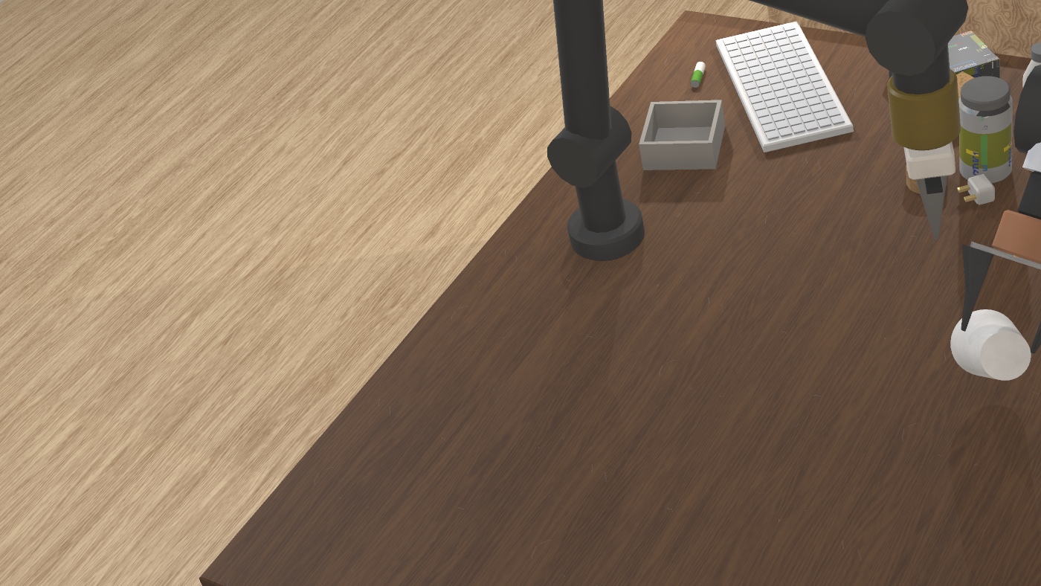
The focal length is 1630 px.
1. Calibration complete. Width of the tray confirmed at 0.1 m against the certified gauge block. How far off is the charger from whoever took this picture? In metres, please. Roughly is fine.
1.8 m
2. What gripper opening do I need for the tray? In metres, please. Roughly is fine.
0.1 m
